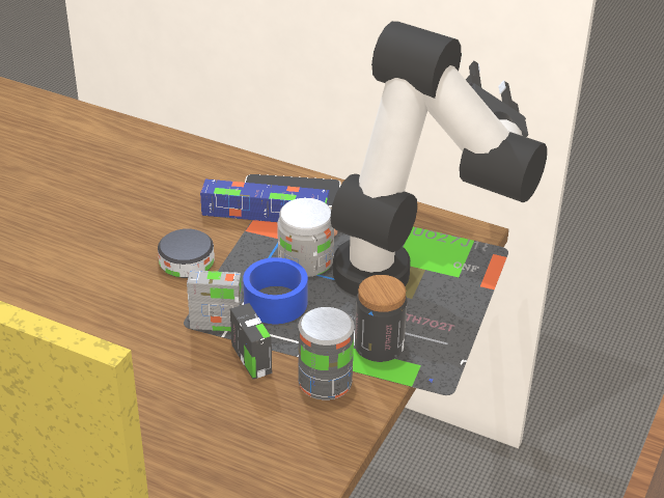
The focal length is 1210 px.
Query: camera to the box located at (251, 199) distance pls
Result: 1.93m
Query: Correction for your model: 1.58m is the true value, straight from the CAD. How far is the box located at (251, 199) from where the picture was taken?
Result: 1.58m
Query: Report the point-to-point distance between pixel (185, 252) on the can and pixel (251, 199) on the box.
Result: 0.13m
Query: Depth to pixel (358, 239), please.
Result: 1.45m
